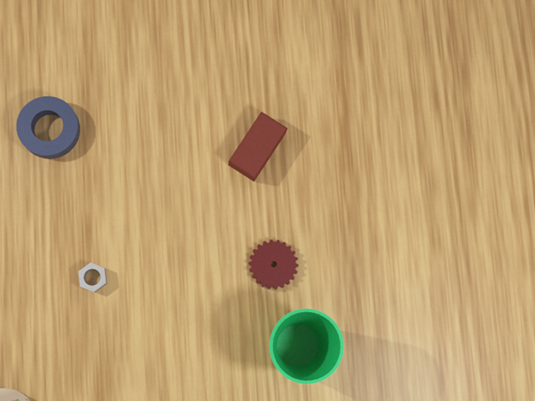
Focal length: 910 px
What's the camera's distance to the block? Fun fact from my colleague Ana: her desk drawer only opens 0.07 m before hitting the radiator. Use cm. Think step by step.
Actual size ≈ 3.3 cm
Endpoints: (244, 138), (271, 155)
Size in pixels = sqrt((271 - 244)^2 + (155 - 138)^2) = 32 px
Depth = focal length * actual size / size in pixels = 910 * 3.3 / 32 = 93.8 cm
